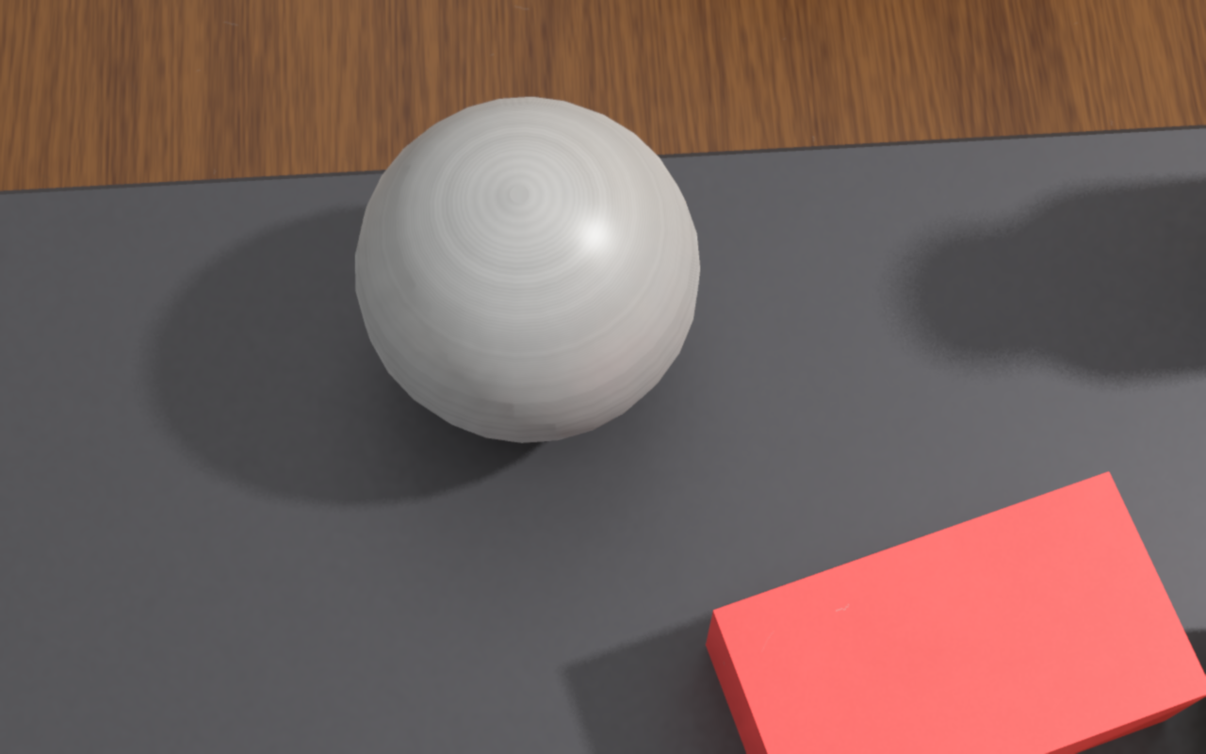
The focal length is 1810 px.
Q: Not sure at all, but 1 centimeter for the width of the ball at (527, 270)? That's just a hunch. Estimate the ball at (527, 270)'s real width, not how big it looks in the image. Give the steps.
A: Depth ≈ 33.9 cm
Edge pixels: (358, 244), (696, 294)
Apparent span = √((696 - 358)² + (294 - 244)²) = 342 px
Physical span = depth × apparent span / focal length = 33.9 × 342 / 1810 = 6.4 cm
